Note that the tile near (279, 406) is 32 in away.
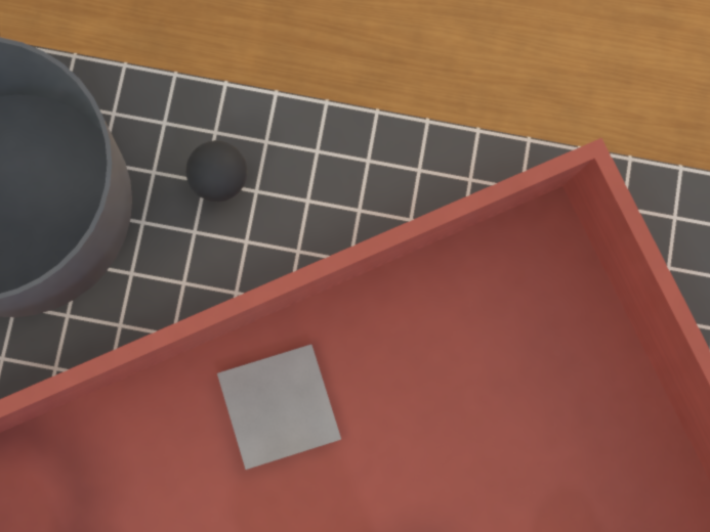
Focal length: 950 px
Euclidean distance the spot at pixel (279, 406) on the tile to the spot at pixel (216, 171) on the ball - 8 in
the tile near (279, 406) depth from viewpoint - 32 in
